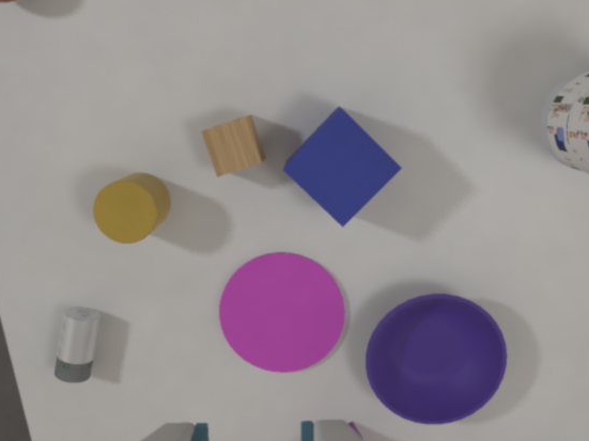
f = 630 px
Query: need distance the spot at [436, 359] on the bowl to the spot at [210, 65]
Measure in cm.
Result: 27.1 cm
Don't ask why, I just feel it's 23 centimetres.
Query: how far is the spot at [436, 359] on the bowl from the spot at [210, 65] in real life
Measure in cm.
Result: 27.1 cm
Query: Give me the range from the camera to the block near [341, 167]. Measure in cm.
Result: 39.5 cm
